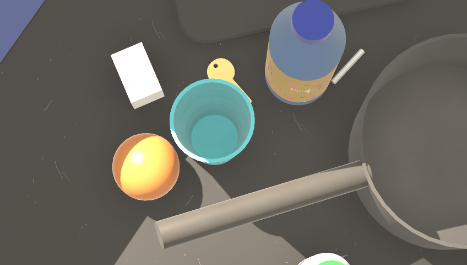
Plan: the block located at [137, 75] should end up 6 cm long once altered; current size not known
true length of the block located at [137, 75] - 5 cm
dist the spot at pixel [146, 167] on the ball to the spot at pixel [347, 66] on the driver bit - 20 cm
